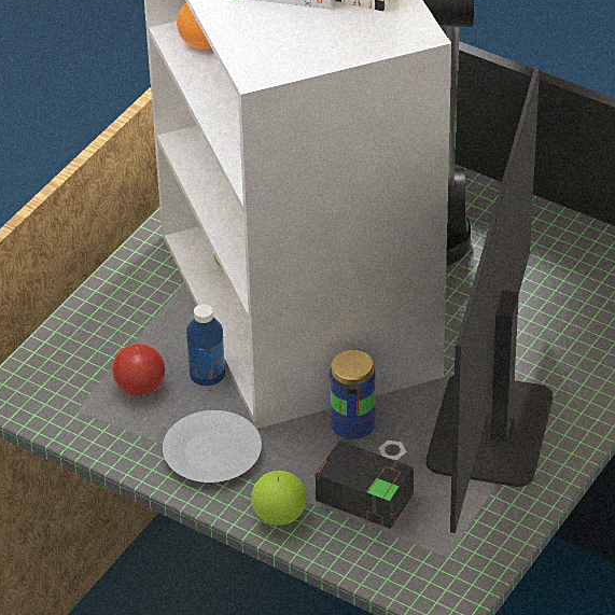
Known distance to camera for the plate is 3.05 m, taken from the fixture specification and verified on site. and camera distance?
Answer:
It's 3.05 m, as stated.
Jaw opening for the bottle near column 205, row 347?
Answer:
0.04 m wide.
